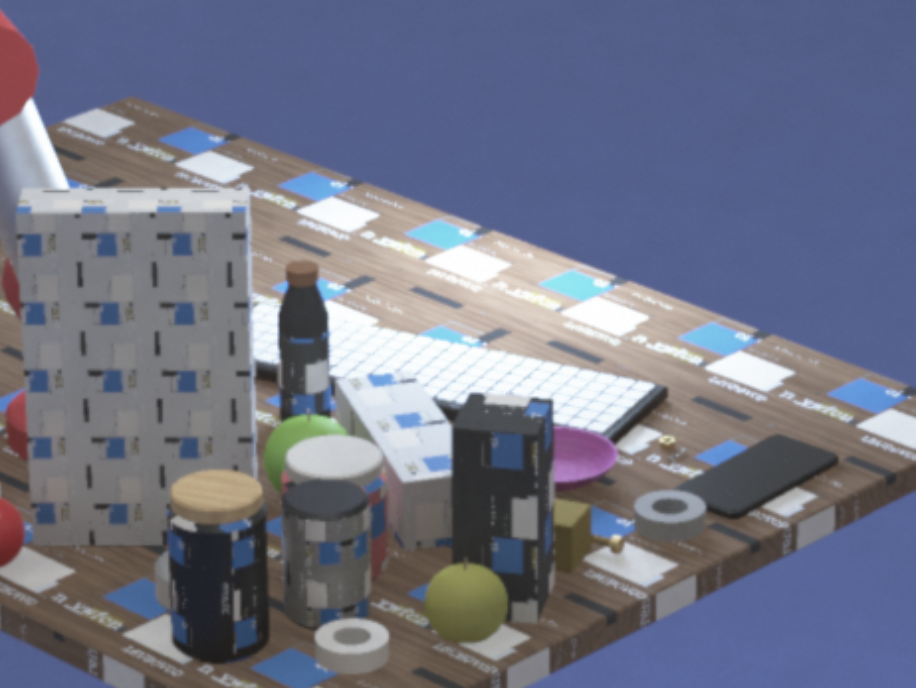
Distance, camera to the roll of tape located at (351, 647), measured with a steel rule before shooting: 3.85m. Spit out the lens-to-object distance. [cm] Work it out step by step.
Distance from the camera ≈ 385.0 cm, as given
So the depth is 385.0 cm.
